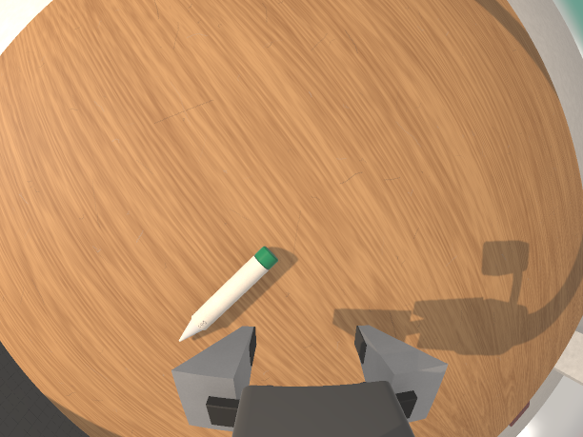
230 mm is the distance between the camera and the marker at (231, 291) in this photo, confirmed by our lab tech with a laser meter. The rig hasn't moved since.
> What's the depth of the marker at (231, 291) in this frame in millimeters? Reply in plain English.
It's 230 mm.
